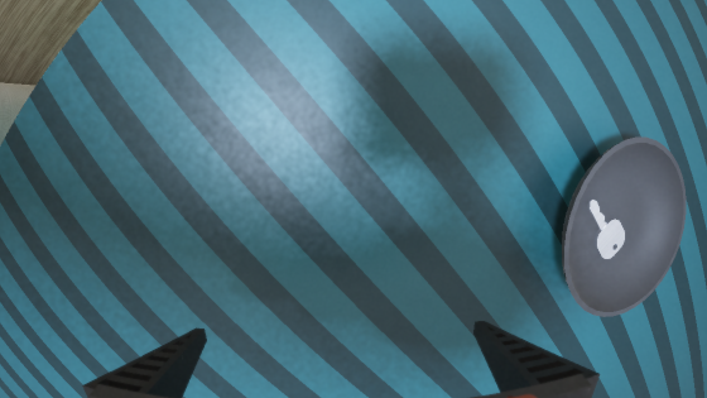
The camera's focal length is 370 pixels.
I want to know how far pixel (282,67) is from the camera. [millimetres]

158 mm

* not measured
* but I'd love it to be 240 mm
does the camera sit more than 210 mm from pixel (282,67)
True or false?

false

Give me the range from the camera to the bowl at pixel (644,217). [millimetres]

179 mm

